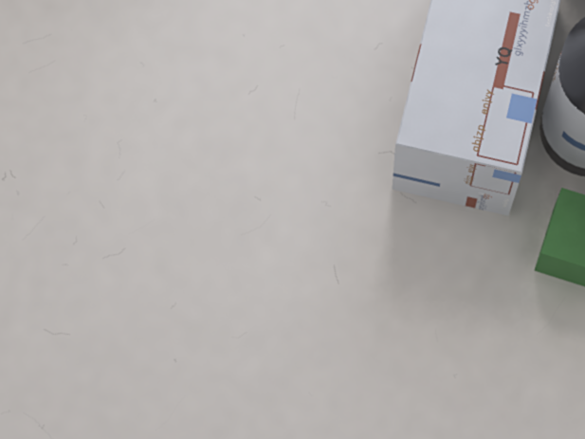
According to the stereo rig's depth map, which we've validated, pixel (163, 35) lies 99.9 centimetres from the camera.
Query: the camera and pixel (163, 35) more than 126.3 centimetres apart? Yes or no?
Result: No.
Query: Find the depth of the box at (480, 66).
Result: 90.2 centimetres.
